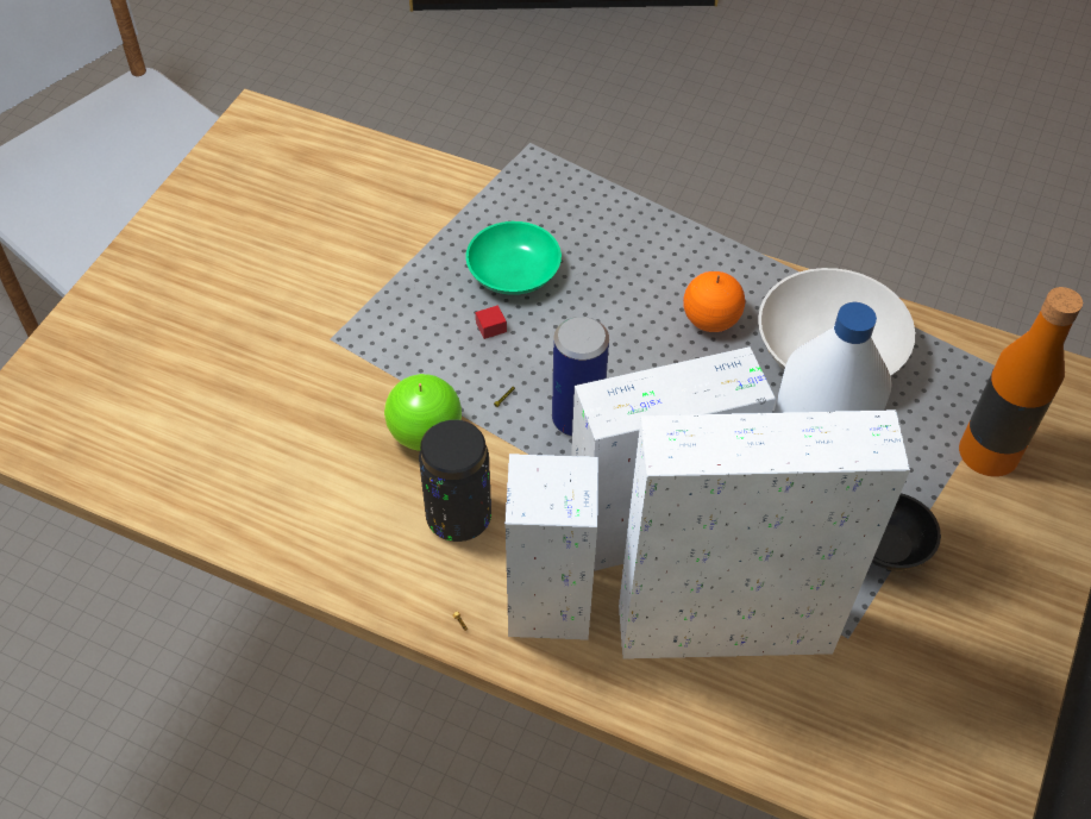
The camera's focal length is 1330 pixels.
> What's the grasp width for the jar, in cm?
about 6.2 cm
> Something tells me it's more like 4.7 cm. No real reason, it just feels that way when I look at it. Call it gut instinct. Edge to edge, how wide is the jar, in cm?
about 6.2 cm
